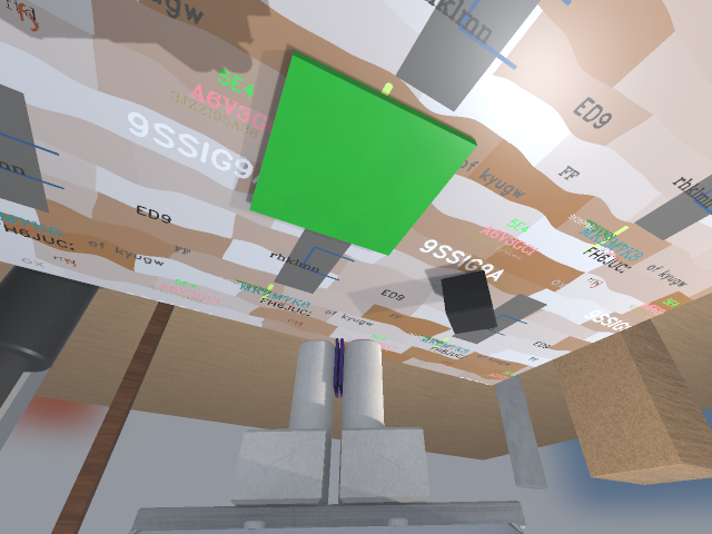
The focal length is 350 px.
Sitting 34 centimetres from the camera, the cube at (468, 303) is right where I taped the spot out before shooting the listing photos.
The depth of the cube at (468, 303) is 34 centimetres.
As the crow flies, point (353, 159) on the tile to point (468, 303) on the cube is 18 centimetres.
